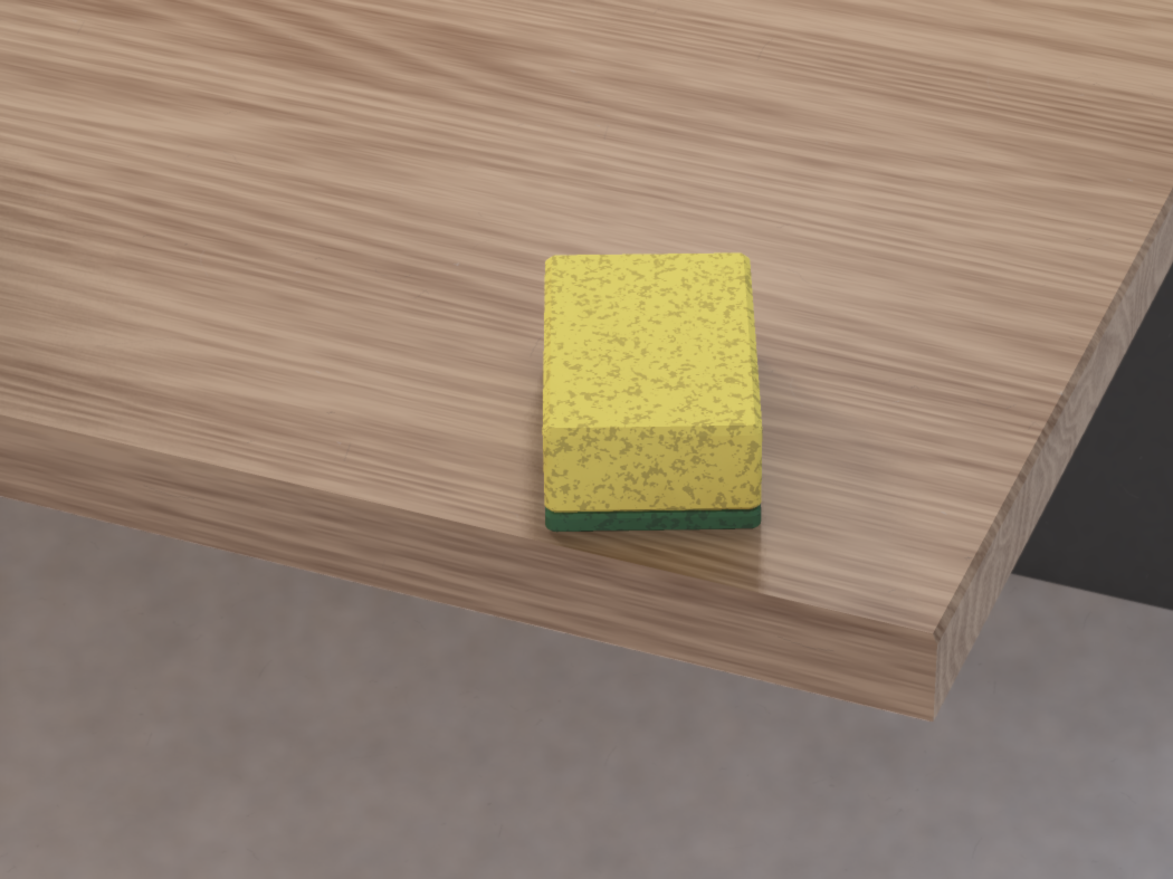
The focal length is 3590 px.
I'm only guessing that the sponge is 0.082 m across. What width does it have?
Roughly 0.059 m
